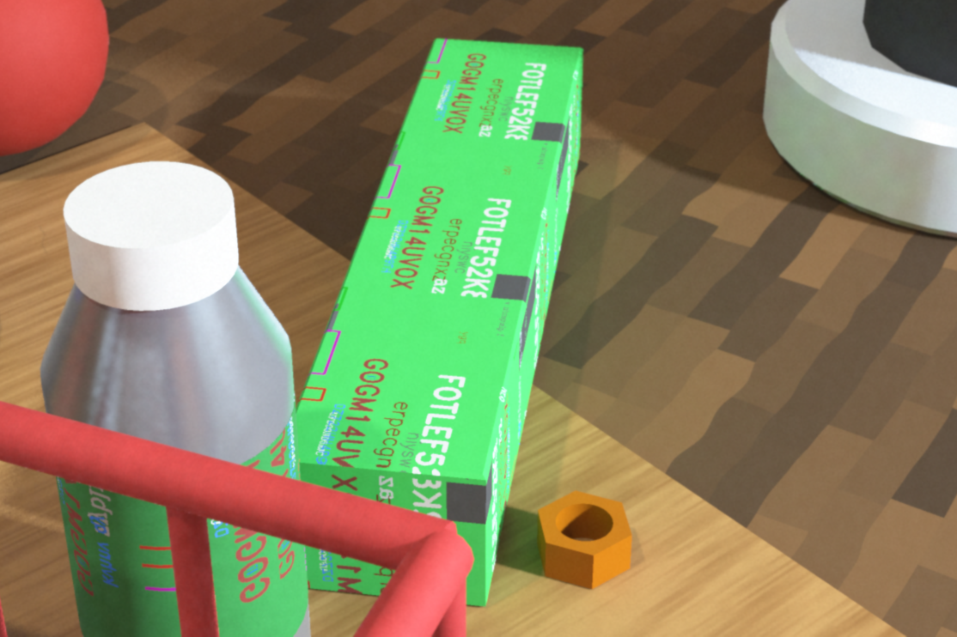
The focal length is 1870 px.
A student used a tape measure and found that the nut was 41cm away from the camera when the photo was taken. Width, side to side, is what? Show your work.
Distance ≈ 41.0 cm (as stated)
Edges: (537, 537), (631, 542)
Span in pixels = √((631 − 537)² + (542 − 537)²) = 94 px
Actual span = distance × span in pixels ÷ focal length = 41.0 × 94 ÷ 1870 = 2.1 cm
